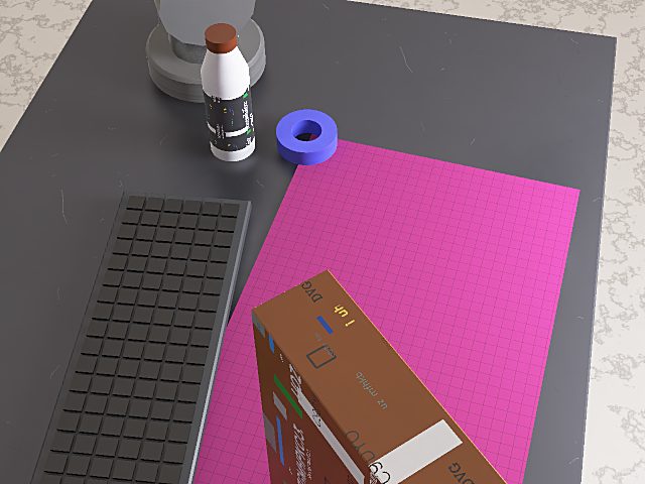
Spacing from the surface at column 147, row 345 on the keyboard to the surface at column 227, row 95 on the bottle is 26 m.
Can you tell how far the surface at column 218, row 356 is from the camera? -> 89.5 cm
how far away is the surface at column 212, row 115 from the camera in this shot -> 102 cm
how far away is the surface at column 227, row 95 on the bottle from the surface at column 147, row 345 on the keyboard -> I think there's been a mix-up: it looks like 26.1 cm, not 26 m.
